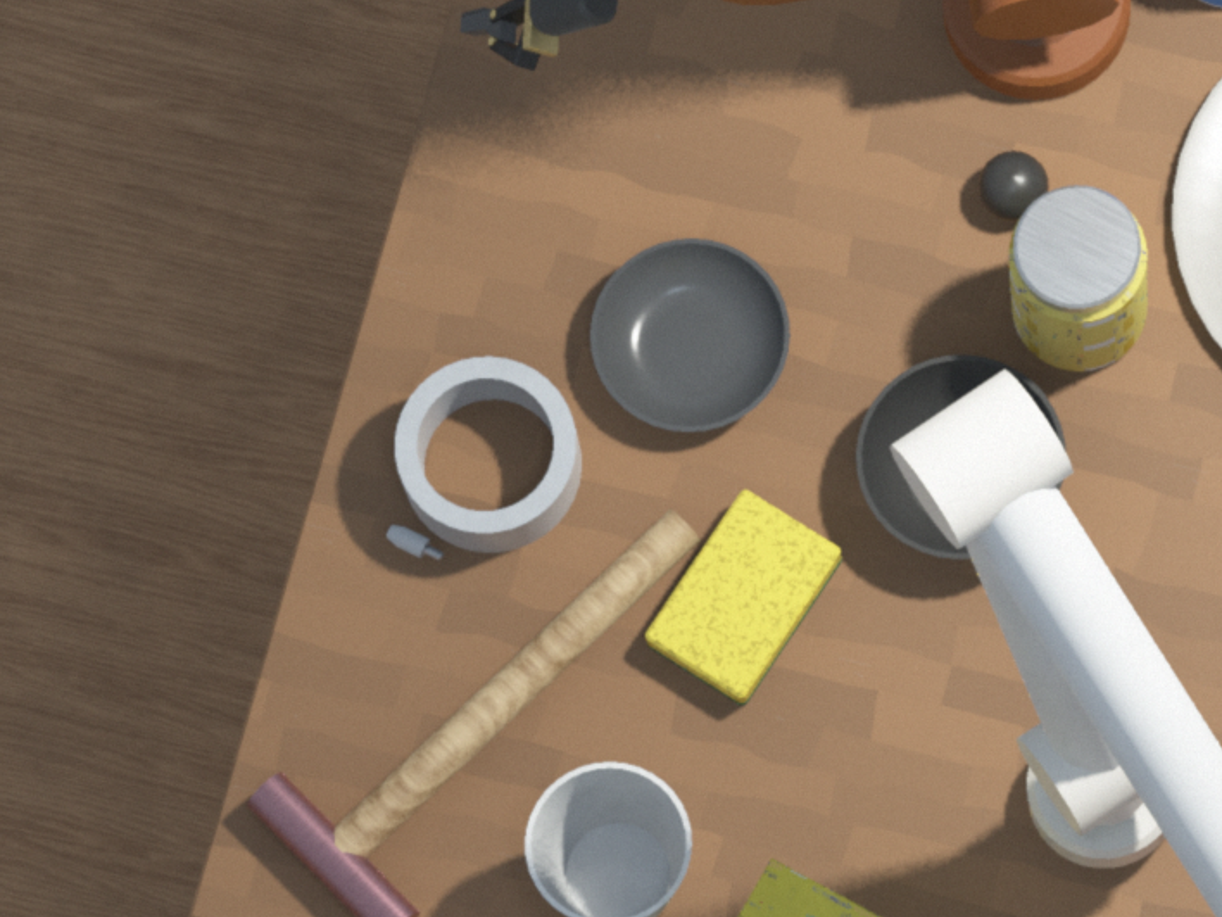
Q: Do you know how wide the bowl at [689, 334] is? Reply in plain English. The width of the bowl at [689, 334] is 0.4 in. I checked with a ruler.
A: I think there's been a mix-up: it looks like 0.4 ft, not 0.4 in.
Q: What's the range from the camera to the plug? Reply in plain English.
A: 15.9 ft or so.
